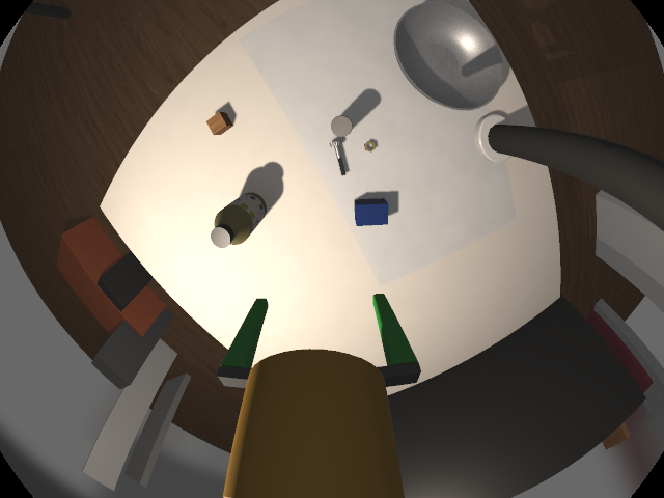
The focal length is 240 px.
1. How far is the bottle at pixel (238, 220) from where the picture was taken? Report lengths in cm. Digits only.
31.5
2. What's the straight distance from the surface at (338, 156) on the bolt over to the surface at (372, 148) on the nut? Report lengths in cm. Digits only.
5.6
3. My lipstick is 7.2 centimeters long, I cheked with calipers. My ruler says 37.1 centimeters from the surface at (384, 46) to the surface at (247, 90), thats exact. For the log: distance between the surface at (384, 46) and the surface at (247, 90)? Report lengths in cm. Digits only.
37.1
